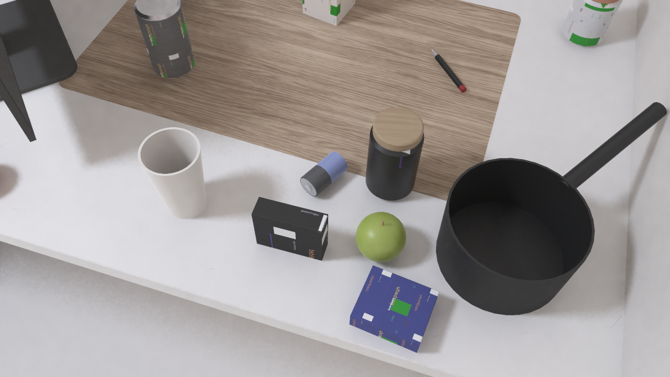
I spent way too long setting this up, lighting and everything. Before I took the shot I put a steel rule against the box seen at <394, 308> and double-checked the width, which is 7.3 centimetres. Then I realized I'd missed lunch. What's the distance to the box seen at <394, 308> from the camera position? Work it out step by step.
True size = 7.3 cm (your figure)
Opposite edges: (360, 295), (427, 321)
Size in pixels = sqrt((427 - 360)^2 + (321 - 295)^2) = 72 px
Focal length ≈ 600 px
Distance = focal length * true size / size in pixels = 600 * 7.3 / 72 = 60.8 cm
